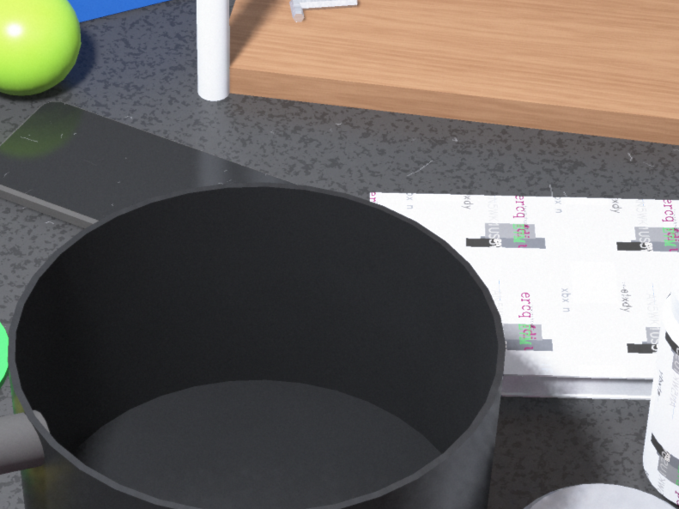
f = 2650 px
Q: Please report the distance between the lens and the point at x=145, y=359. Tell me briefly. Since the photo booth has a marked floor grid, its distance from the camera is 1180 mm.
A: From what you told me, 1180 mm.
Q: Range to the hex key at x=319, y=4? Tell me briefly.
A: 1407 mm.
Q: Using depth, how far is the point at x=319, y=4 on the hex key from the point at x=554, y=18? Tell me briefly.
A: It comes to 125 mm.
